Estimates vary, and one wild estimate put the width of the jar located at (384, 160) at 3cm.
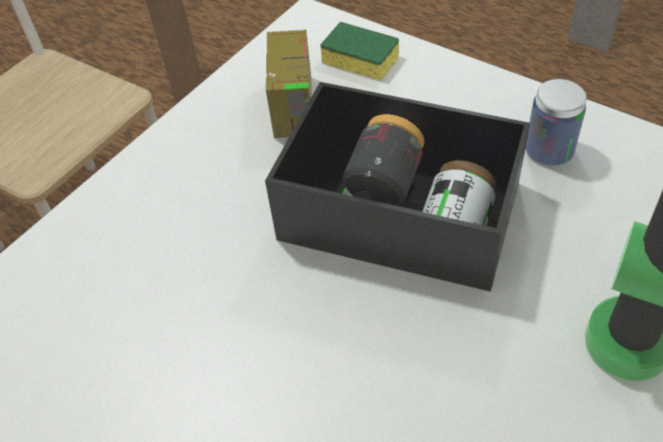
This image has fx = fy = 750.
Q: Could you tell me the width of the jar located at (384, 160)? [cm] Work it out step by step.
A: Depth ≈ 93.4 cm
Edges: (355, 148), (414, 171)
Size in pixels = √((414 - 355)² + (171 - 148)²) = 63 px
Real size = depth · size in pixels / focal length = 93.4 · 63 / 750 = 7.8 cm
